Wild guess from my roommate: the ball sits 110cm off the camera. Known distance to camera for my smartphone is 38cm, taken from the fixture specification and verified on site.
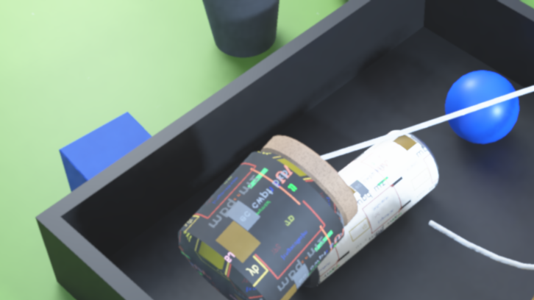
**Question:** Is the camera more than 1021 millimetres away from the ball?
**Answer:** no

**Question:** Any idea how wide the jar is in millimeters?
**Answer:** It measures about 79 millimetres.

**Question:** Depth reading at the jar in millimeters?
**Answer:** About 699 millimetres from the camera.

